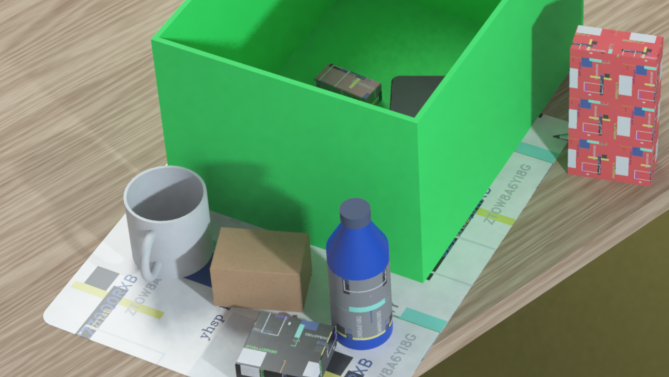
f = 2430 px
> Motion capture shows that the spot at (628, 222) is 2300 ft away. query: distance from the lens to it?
2300 ft can't be right. It looks like about 8.3 ft.
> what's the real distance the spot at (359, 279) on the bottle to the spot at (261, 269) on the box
around 0.4 ft
